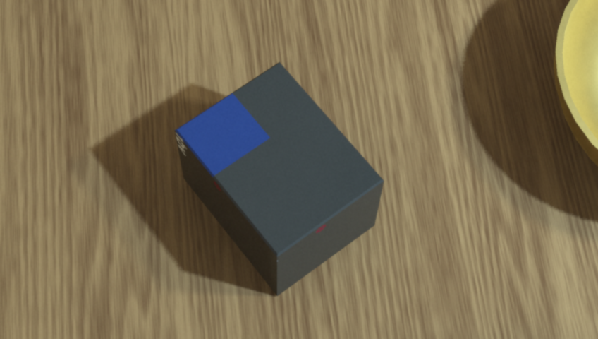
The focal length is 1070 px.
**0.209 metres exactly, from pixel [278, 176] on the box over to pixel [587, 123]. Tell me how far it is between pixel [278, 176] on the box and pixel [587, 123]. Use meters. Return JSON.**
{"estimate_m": 0.209}

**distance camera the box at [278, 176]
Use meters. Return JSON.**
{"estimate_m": 0.598}

